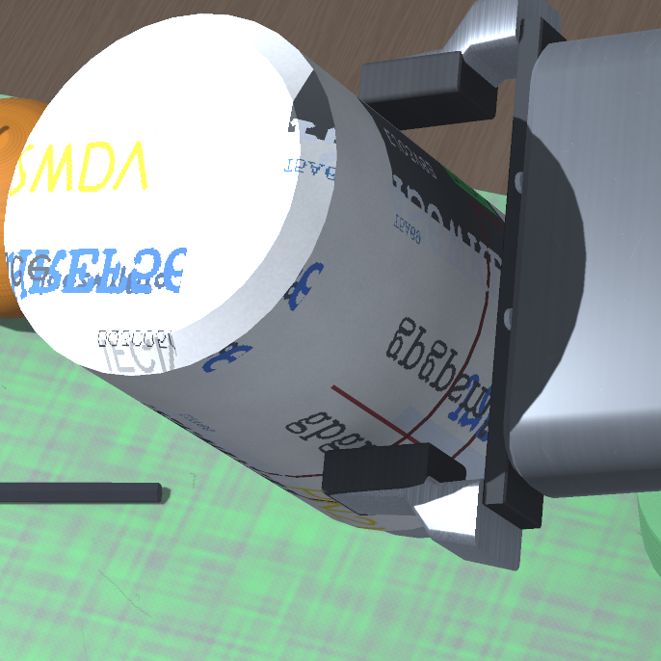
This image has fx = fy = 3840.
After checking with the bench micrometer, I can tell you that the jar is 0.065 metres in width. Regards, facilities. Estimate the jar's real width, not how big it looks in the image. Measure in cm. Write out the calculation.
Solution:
Actual size: about 6.5 cm (given)
There's nothing to calculate: the width is 6.5 cm.
